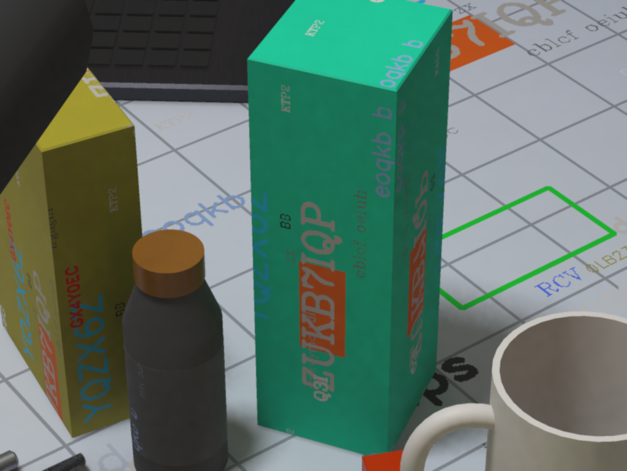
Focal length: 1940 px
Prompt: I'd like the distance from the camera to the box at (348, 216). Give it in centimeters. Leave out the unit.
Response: 79.8

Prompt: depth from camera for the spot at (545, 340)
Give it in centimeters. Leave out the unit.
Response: 80.6

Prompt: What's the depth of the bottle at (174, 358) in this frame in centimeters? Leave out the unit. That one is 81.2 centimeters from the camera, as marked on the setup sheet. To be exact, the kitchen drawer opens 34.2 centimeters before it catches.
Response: 81.2

